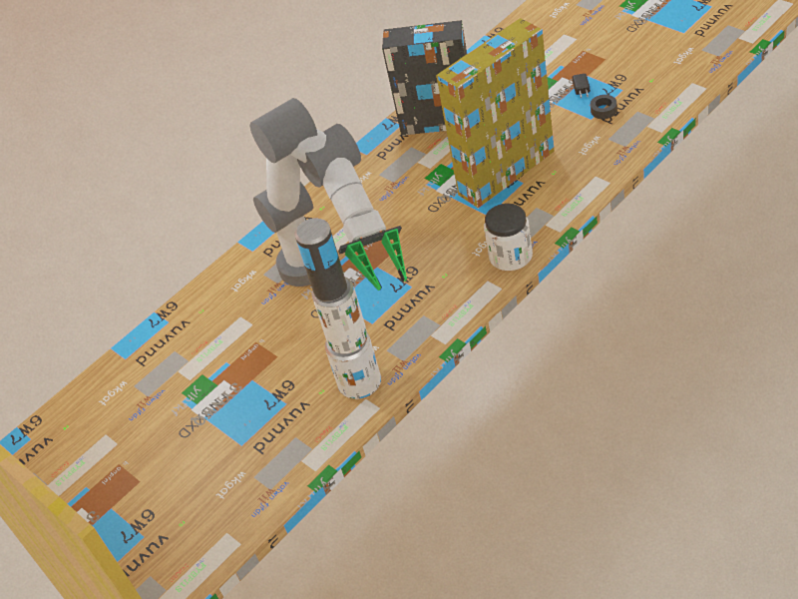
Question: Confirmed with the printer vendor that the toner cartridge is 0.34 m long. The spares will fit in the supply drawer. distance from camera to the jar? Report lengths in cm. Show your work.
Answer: Physical span ≈ 11.8 cm
Edges: (502, 203), (513, 269)
Span in the image = sqrt((513 - 502)^2 + (269 - 203)^2) = 67 px
Focal length ≈ 1220 px
Distance = focal length * physical span / span in the image = 1220 * 11.8 / 67 = 214.9 cm
